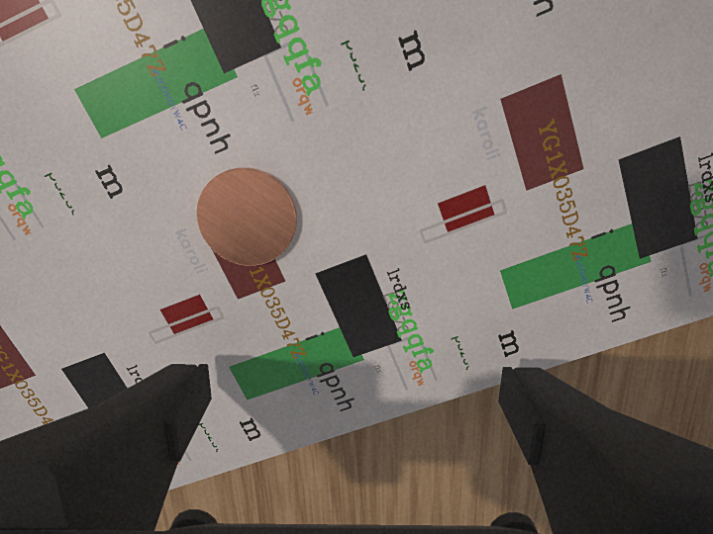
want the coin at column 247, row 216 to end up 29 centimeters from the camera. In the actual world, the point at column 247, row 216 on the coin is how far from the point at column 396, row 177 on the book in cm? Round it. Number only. 3
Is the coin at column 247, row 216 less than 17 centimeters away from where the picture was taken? Yep
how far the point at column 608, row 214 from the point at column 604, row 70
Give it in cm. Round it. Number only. 3
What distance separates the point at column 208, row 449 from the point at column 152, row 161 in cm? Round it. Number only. 8
